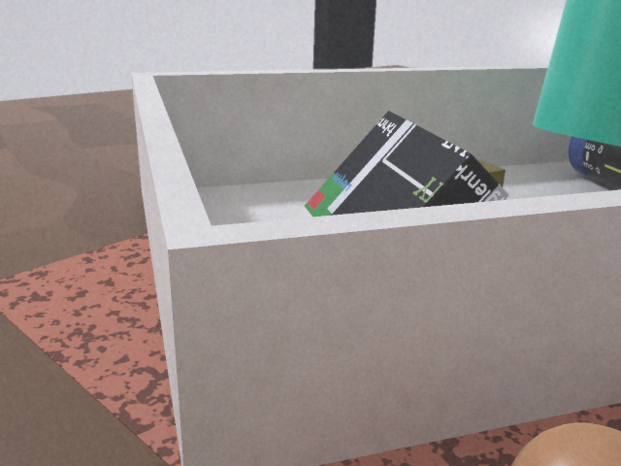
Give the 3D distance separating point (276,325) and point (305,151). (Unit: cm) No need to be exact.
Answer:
I get 26 centimeters.
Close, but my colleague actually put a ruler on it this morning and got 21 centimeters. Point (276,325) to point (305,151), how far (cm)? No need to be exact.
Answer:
It comes to 21 centimeters.
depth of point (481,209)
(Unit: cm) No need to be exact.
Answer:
The camera is 14 centimeters from point (481,209).
